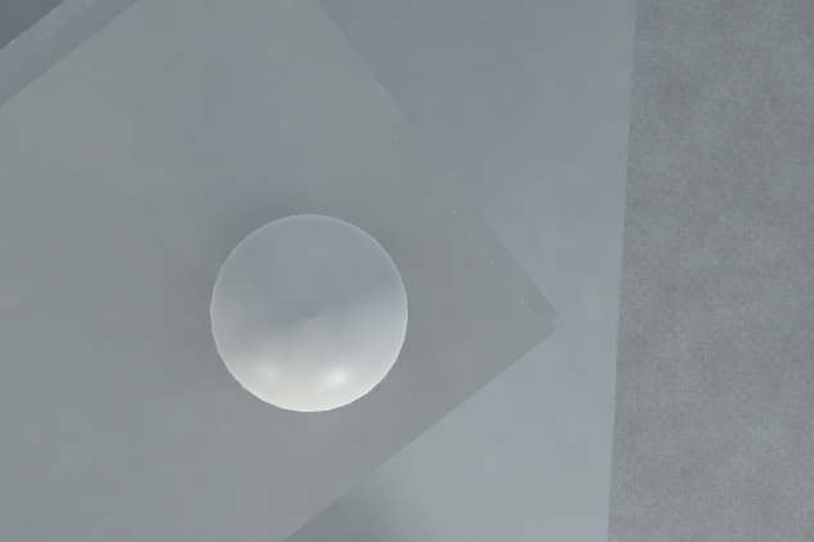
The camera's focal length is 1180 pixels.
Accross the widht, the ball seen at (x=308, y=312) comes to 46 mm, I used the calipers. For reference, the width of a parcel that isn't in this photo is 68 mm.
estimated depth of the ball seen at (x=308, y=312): 264 mm
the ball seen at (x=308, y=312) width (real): 46 mm
